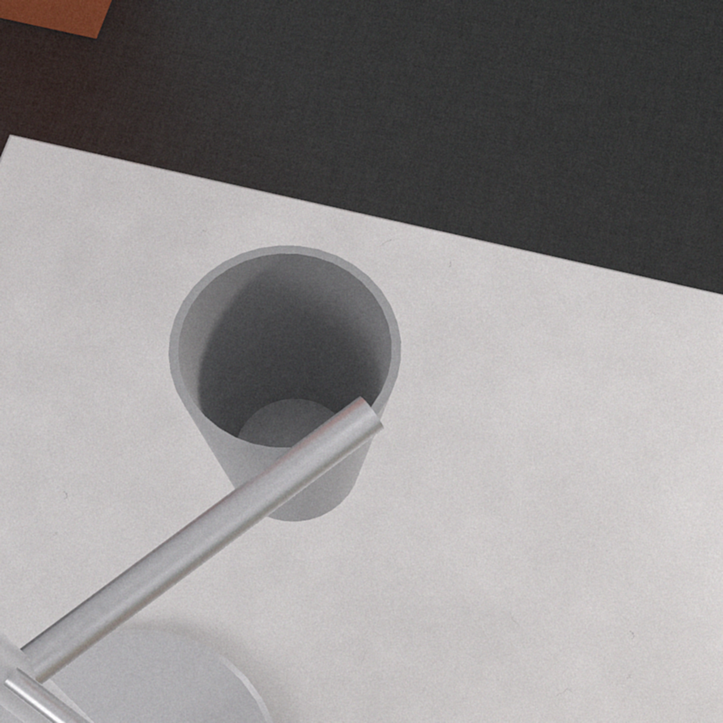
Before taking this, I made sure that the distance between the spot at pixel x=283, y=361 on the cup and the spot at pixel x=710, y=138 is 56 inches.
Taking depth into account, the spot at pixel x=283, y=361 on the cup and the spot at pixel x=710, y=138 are 56 inches apart.
